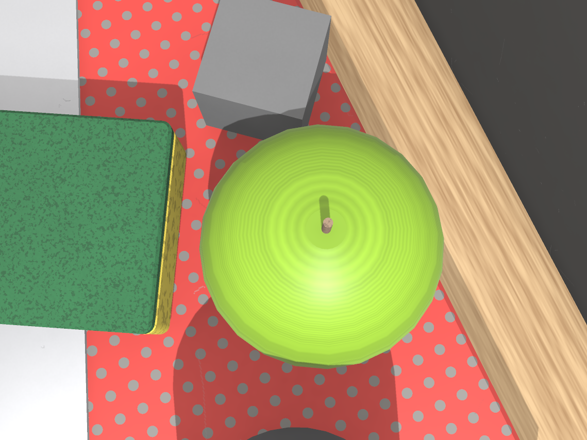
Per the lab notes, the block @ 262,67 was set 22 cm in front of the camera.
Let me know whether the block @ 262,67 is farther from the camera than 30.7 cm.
Nope.
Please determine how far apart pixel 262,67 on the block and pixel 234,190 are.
About 4.9 cm.
